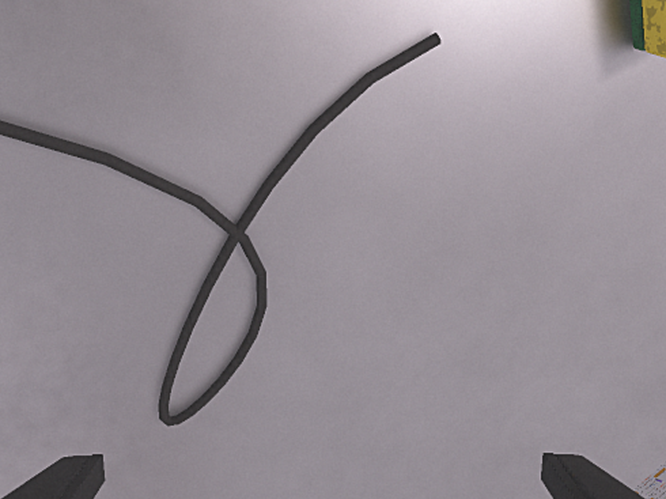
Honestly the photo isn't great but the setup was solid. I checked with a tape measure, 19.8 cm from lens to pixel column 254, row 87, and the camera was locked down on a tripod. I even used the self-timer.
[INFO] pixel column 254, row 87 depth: 19.8 cm
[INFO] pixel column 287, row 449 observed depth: 30.8 cm
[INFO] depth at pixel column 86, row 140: 19.1 cm
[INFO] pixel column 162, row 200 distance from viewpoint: 21 cm
